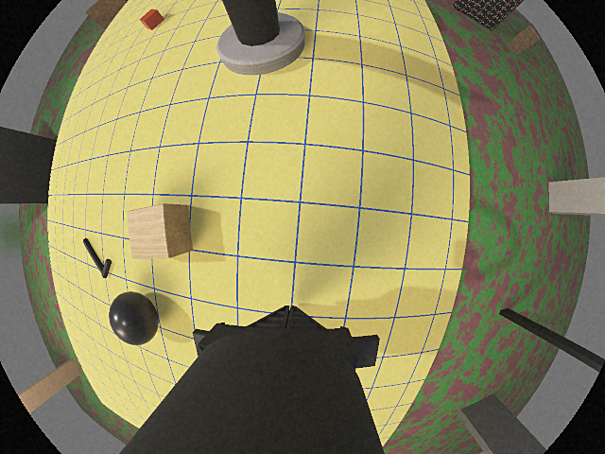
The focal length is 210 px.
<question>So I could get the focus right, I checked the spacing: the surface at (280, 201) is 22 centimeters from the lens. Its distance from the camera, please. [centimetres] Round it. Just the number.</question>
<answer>22</answer>
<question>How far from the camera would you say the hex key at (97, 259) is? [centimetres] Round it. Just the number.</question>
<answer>22</answer>
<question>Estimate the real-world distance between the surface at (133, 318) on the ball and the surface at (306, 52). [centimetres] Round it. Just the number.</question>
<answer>40</answer>
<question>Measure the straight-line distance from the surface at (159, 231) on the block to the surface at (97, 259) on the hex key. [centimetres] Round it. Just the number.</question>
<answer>22</answer>
